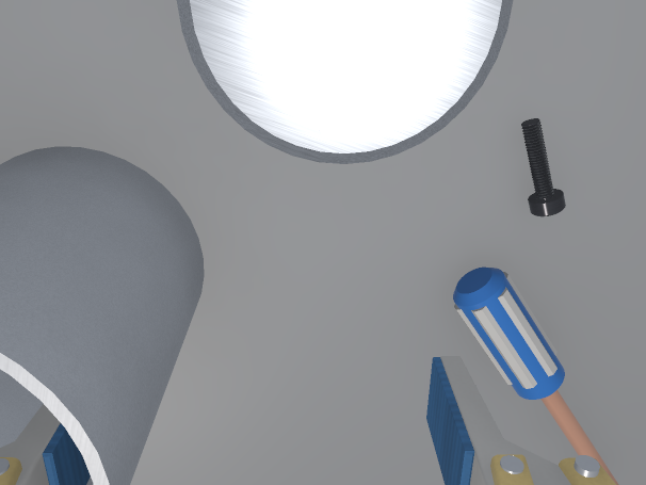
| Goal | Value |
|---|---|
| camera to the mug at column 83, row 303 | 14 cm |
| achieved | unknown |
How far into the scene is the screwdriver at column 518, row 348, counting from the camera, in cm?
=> about 20 cm
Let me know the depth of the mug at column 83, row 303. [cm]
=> about 12.3 cm
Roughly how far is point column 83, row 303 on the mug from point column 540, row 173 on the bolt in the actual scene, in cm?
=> about 14.3 cm
